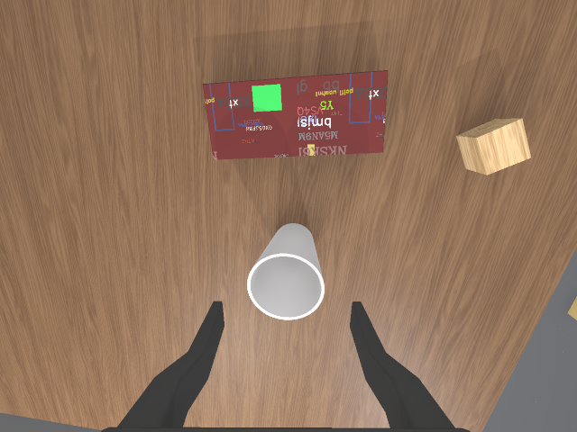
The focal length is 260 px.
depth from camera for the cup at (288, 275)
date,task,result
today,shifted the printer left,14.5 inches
Around 12.5 inches
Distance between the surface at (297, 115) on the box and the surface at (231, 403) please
Around 19 inches
